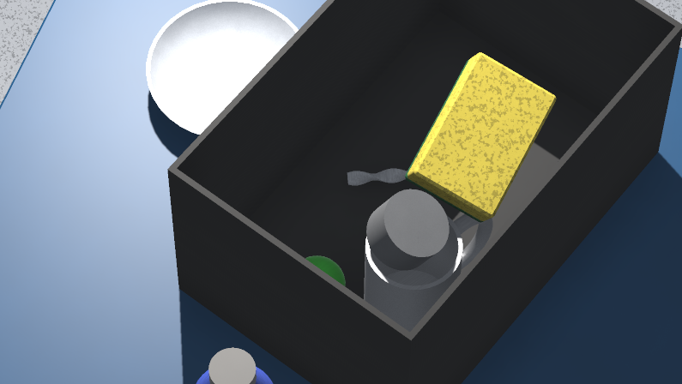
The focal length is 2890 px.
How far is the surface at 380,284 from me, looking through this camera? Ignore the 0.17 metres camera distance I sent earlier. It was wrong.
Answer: 1.93 metres.
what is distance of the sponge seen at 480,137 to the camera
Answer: 1.94 metres.
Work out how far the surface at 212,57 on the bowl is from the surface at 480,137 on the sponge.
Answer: 0.27 metres.
